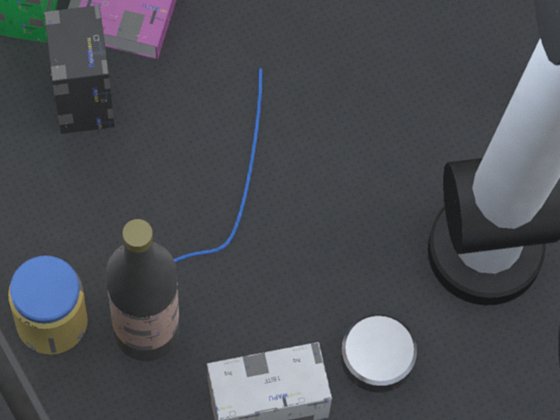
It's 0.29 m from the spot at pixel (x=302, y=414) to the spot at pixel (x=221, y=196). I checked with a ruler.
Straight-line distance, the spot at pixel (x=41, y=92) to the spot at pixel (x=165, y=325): 0.38 m.
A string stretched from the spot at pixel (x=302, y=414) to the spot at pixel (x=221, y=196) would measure 0.29 m.
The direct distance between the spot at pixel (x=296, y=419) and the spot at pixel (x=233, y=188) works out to 0.29 m.
